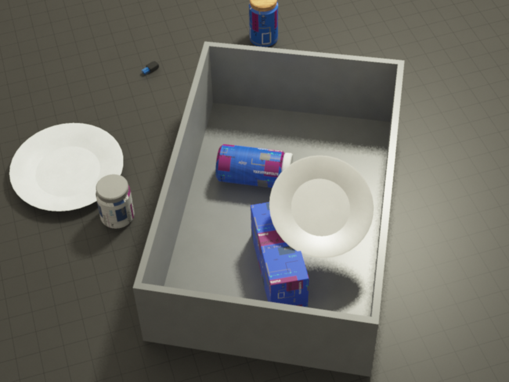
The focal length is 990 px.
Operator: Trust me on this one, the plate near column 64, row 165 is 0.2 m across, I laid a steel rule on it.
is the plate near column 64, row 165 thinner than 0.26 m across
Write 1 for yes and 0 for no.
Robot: 1
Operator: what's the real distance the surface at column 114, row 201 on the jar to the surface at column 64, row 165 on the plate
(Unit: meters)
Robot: I get 0.19 m.
